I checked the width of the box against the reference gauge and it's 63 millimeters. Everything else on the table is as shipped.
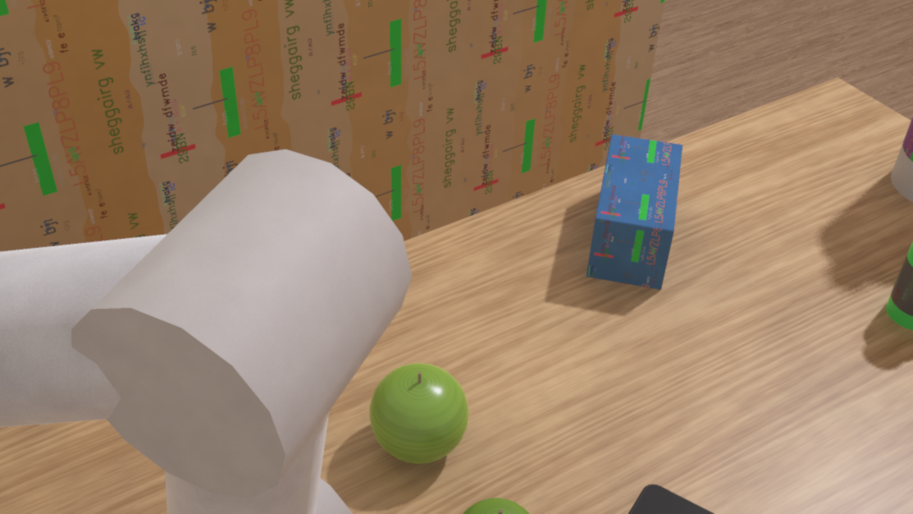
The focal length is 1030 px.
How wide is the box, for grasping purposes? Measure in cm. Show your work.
Physical size: about 6.3 cm (from the question)
Answer: 6.3 cm
